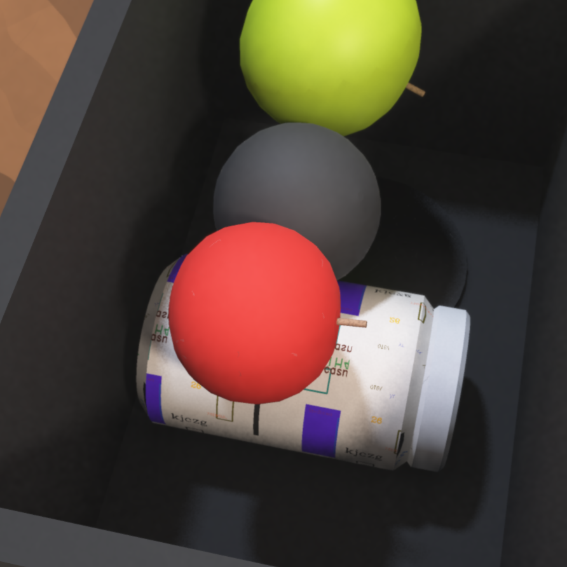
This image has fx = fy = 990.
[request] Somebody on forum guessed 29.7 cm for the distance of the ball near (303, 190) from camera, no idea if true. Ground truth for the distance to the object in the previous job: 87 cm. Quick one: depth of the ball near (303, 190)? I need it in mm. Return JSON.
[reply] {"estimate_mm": 362}
